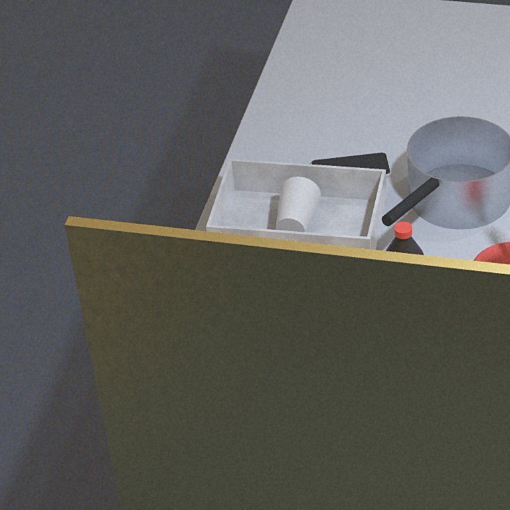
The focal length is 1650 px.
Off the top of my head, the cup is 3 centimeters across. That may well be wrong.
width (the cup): 7 centimeters
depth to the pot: 321 centimeters
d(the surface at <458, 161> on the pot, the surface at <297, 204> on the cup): 36 centimeters
